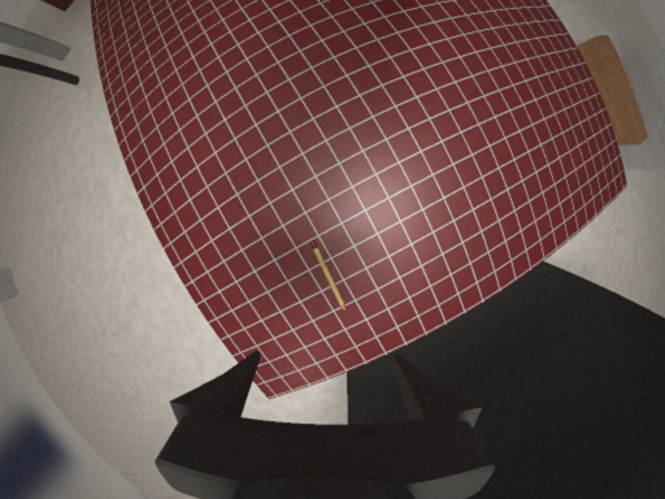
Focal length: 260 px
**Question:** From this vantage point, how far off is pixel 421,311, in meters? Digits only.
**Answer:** 0.372

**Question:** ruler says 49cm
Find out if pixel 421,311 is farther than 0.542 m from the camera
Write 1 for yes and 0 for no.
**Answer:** 0

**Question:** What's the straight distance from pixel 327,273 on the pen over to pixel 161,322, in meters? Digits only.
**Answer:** 1.654

